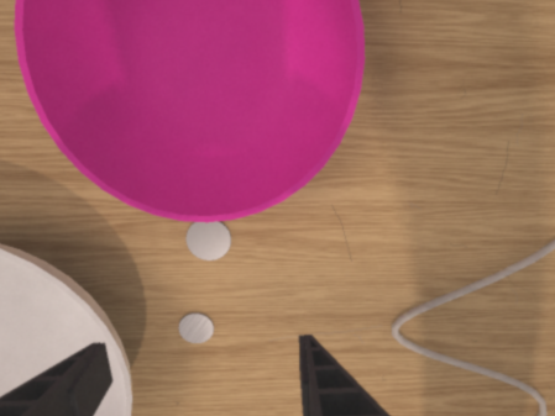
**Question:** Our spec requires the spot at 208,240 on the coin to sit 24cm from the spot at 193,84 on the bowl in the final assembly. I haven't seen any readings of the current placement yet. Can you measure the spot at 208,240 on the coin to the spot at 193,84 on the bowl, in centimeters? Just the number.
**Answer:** 8.2

